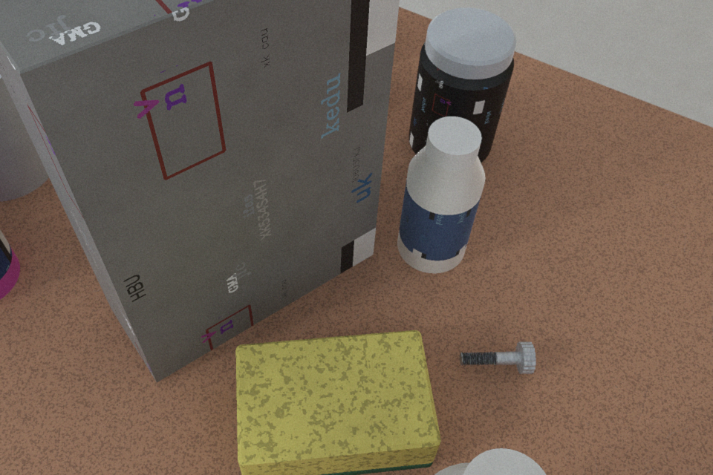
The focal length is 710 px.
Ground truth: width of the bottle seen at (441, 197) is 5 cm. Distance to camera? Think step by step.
True size = 5.0 cm (your figure)
Edge pixels: (405, 185), (478, 203)
Size in the image = sqrt((478 - 405)^2 + (203 - 185)^2) = 75 px
Distance = focal length * true size / size in the image = 710 * 5.0 / 75 = 47.3 cm
